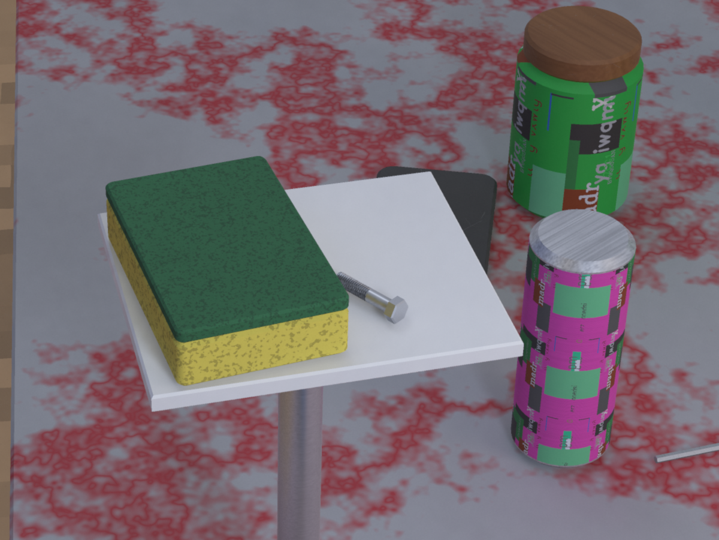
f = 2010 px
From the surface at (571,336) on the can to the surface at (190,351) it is 30 cm.
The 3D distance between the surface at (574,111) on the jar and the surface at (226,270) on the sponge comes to 46 cm.
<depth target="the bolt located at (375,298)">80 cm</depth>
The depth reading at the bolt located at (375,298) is 80 cm.
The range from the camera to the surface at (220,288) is 77 cm.
